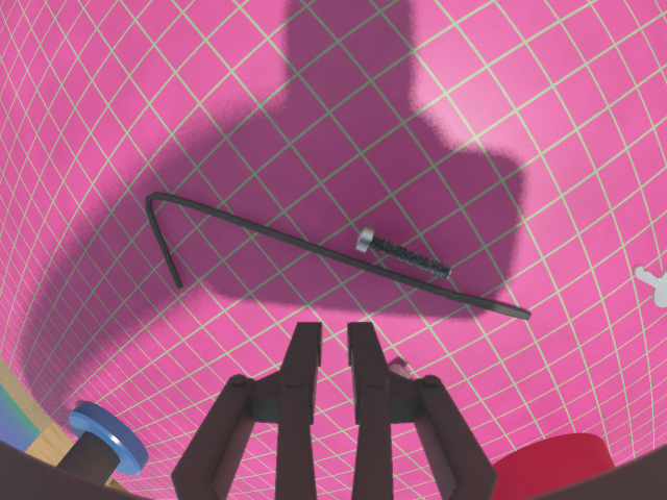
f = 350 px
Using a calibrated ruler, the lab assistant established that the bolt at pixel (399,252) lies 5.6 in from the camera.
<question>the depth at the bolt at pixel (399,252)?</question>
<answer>5.6 in</answer>
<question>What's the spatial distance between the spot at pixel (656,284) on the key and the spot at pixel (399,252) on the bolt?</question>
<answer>Around 5.8 in</answer>
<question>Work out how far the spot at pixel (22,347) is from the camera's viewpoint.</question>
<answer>Around 10.2 in</answer>
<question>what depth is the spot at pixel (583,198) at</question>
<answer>Around 5 in</answer>
